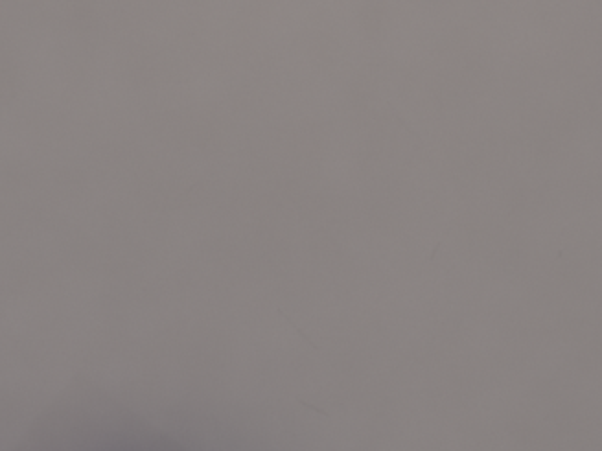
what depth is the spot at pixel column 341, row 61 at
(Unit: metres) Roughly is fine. 0.22
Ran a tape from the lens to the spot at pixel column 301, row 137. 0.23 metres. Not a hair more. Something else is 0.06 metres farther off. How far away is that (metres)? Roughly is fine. 0.29
